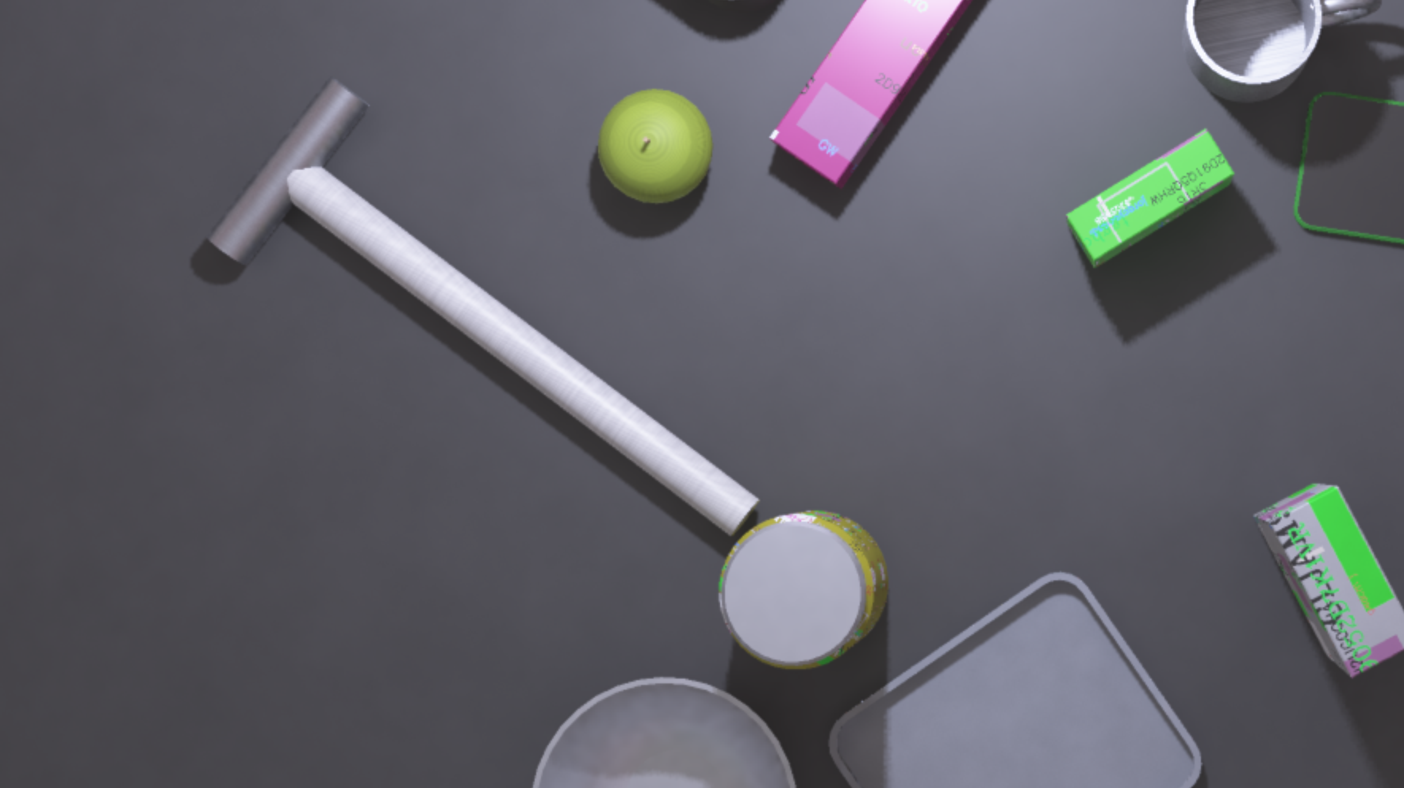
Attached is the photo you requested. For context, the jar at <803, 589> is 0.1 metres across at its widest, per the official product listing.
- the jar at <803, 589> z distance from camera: 1.83 metres
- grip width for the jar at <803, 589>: 0.1 metres
